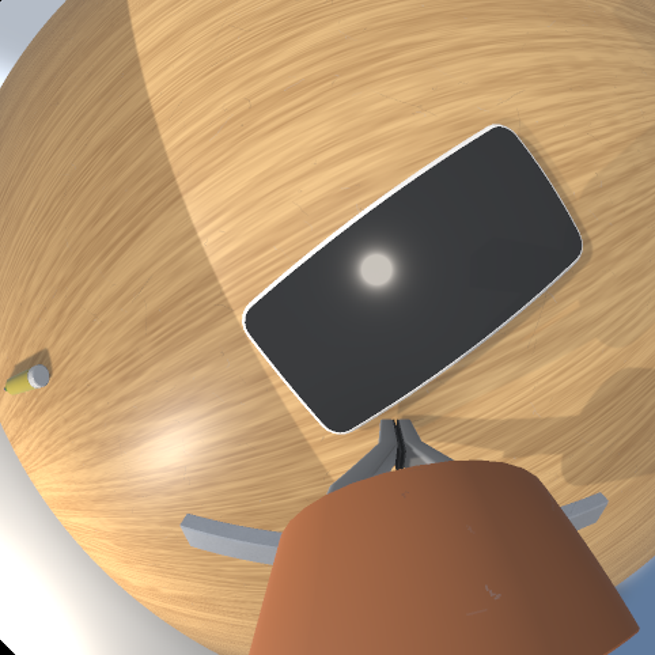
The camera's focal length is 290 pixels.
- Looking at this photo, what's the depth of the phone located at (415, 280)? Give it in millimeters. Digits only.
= 103
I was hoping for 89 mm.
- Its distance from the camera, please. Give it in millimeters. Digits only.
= 103
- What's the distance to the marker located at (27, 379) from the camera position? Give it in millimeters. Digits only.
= 147
